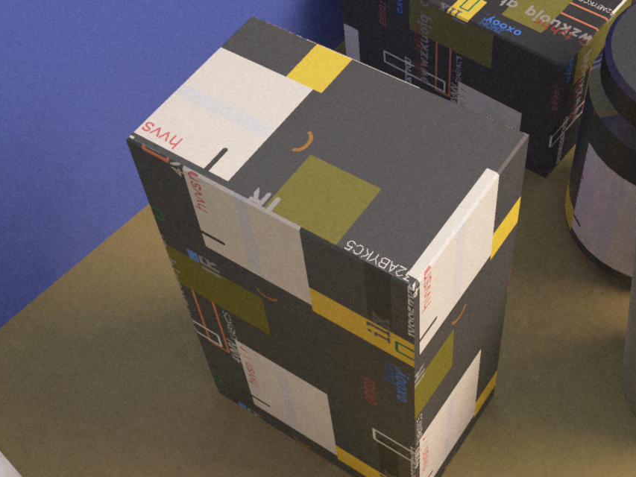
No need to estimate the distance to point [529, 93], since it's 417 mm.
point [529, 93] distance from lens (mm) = 417
